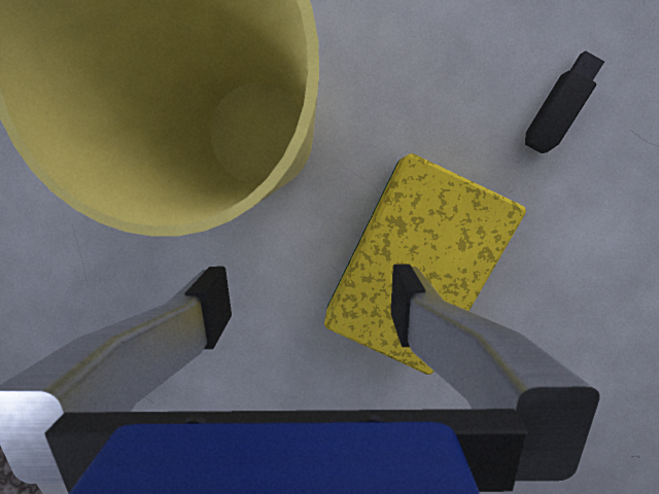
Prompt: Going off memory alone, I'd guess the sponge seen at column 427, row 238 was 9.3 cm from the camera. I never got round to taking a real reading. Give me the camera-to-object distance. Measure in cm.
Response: 16.9 cm

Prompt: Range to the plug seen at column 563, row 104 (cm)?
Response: 17.4 cm

